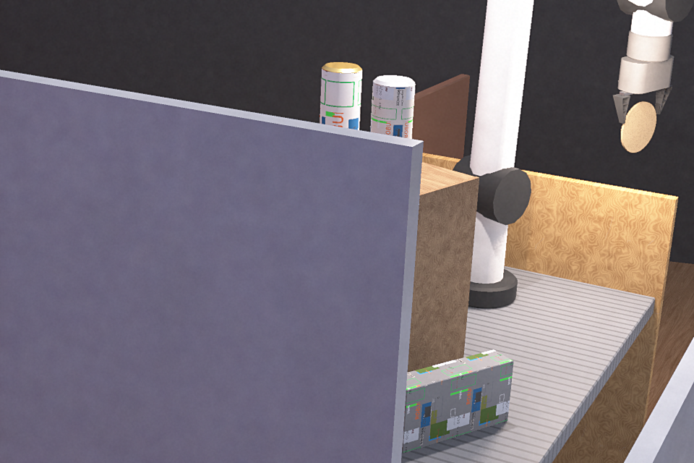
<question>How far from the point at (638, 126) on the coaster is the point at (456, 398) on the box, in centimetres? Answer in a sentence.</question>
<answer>I'd say 85.6 centimeters.</answer>
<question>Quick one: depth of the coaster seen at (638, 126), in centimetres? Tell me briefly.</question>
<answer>Depth: 208.8 centimeters.</answer>
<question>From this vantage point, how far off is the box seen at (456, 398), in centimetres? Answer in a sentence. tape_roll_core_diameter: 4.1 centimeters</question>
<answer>It's about 143.8 centimeters away.</answer>
